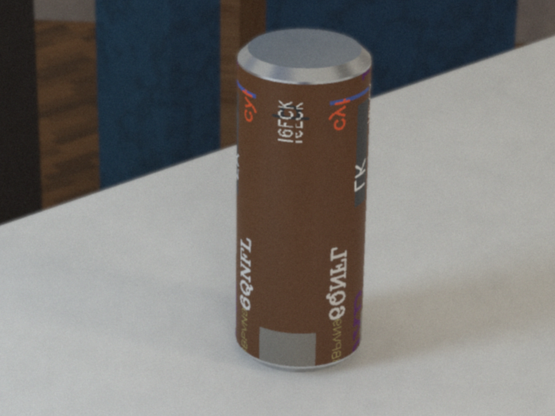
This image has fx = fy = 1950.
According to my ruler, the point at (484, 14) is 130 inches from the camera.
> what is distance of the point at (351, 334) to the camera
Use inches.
38 inches
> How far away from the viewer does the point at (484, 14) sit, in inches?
130 inches
